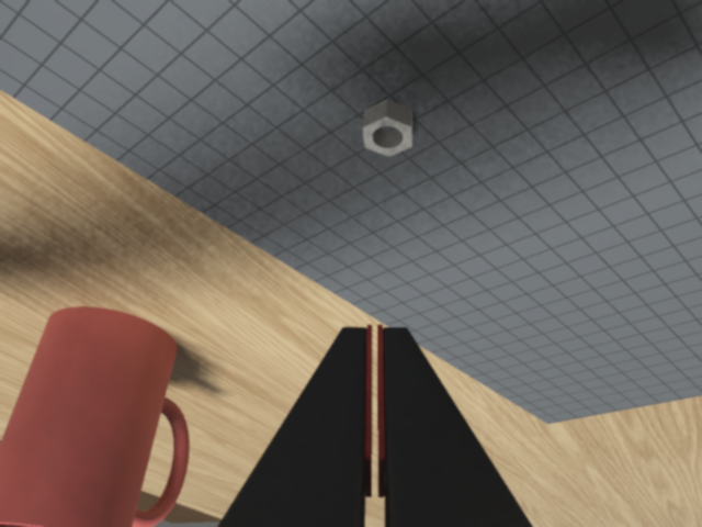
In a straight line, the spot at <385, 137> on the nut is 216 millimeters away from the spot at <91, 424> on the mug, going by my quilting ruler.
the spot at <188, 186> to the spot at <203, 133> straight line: 33 millimeters
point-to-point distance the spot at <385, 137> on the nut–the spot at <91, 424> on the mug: 216 millimeters
